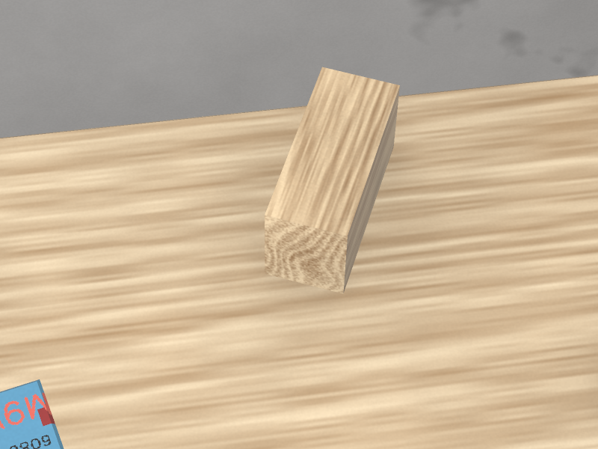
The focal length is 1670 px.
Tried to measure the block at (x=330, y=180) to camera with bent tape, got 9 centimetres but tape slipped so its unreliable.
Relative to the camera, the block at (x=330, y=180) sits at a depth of 46.7 centimetres.
